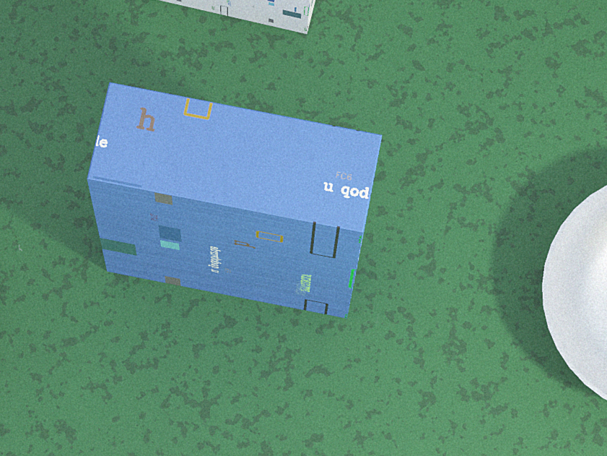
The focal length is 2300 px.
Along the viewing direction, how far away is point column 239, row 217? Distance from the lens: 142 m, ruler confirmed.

It looks closer to 142 centimeters, so I'd double-check that 142 m.

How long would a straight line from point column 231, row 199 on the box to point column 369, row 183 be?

About 8 centimeters

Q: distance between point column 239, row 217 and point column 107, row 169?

About 9 centimeters

